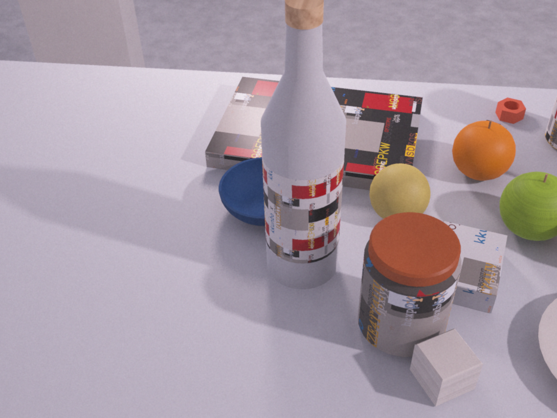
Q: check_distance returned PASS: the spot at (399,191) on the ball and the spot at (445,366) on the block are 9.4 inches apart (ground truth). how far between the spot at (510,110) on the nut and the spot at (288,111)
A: 19.9 inches
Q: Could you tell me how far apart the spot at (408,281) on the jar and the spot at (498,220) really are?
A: 11.4 inches
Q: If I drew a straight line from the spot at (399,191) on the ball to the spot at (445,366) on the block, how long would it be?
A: 9.4 inches
